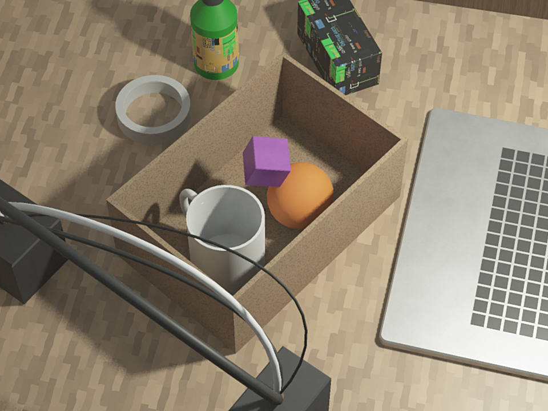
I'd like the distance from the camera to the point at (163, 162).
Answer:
It's roughly 1.52m from the lens.
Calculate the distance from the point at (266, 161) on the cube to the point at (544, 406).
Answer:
That's roughly 0.42m.
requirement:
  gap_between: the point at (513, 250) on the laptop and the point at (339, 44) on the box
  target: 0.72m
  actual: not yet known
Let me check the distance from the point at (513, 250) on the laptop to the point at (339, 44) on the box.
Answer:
Roughly 0.35m in a straight line.
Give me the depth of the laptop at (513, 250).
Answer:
Close to 1.57m.
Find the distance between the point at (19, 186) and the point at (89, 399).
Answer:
Close to 0.31m.
